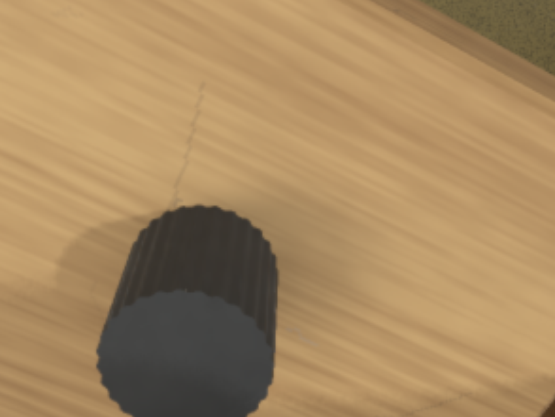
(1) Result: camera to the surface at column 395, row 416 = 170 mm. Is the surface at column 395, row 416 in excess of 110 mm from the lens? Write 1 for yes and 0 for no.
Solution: 1
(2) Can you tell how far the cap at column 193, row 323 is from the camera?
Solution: Around 129 mm
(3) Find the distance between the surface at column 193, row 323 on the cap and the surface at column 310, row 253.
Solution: Around 33 mm
